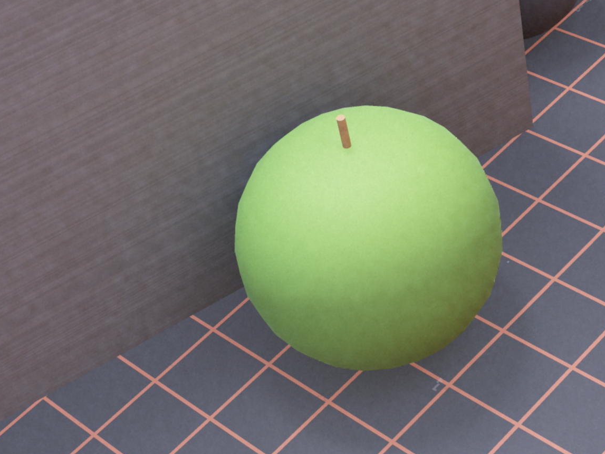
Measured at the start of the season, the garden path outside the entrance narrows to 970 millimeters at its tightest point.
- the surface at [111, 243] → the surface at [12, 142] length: 52 millimeters
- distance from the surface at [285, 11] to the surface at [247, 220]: 62 millimeters
